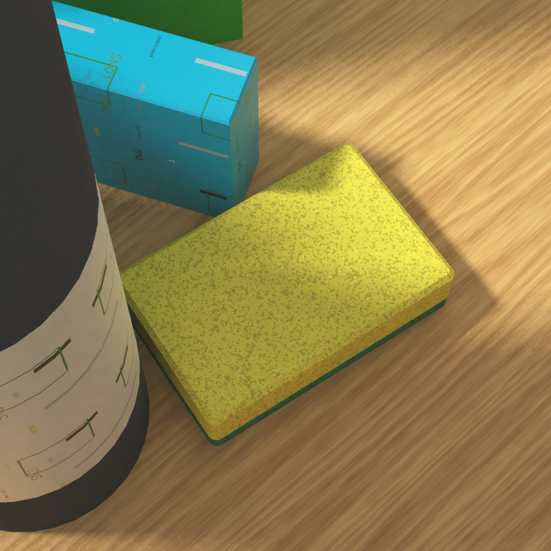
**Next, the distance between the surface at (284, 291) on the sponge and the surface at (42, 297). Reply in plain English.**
I'd say 165 mm.

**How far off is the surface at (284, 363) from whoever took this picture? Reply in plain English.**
Depth: 438 mm.

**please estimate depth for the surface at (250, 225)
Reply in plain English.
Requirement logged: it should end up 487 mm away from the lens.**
Approximately 462 mm.

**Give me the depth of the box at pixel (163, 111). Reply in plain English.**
Estimated at 432 mm.

